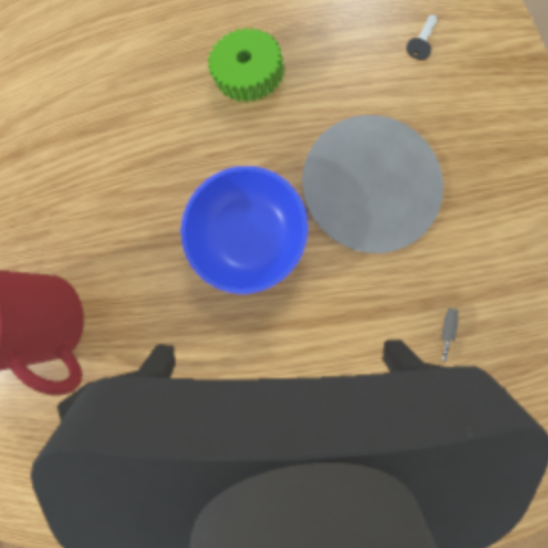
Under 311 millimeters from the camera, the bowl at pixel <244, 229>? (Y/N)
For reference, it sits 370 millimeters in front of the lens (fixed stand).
N

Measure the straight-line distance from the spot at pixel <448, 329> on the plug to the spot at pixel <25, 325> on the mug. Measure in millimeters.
361 millimeters

